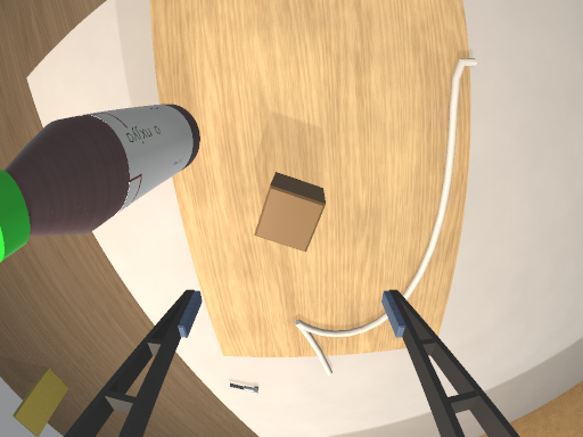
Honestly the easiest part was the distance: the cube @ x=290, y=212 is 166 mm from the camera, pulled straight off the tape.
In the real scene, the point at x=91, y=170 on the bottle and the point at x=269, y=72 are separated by 122 mm, point to point.
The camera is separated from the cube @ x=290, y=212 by 166 mm.
